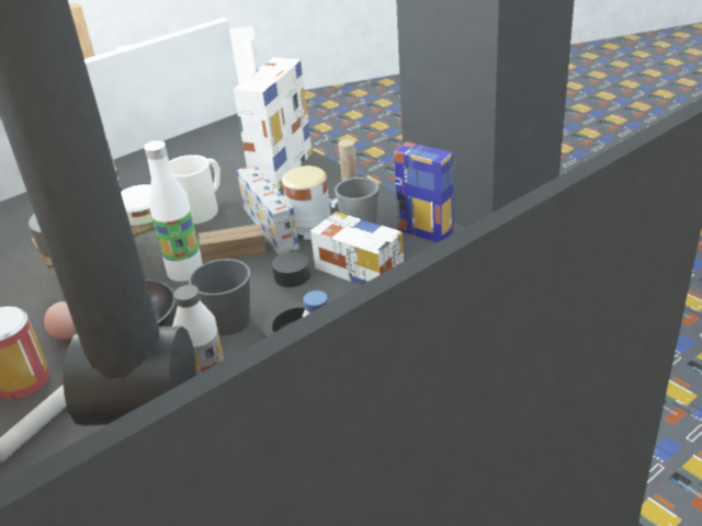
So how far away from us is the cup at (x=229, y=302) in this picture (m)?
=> 1.1
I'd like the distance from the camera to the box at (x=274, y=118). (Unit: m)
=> 1.435
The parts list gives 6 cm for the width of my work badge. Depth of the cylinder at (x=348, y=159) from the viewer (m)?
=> 1.444
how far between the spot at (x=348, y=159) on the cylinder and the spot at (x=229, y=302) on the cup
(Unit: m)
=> 0.457
